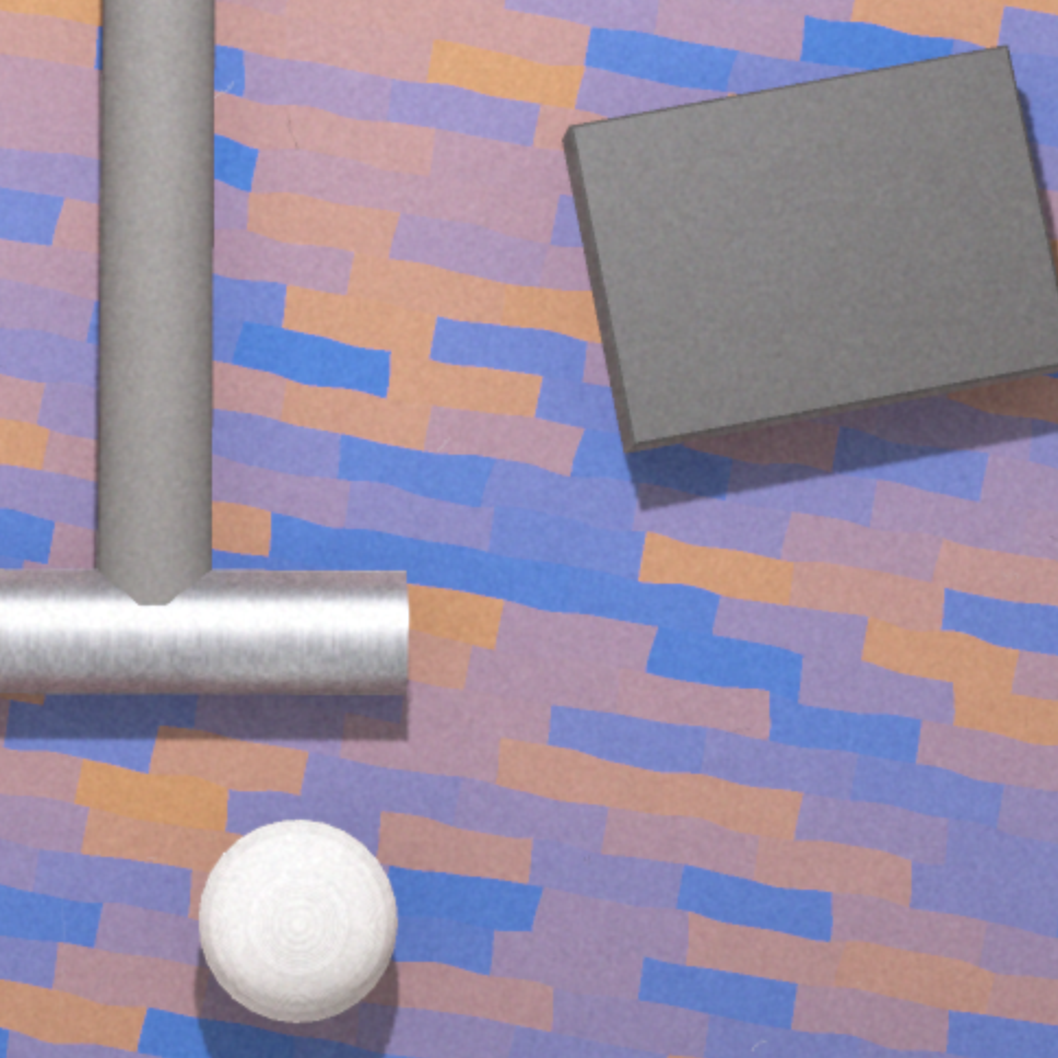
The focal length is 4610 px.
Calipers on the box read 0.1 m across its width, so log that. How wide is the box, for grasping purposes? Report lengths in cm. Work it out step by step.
Actual size ≈ 10.0 cm, as given
No estimate is needed, so the answer is 10.0 cm.
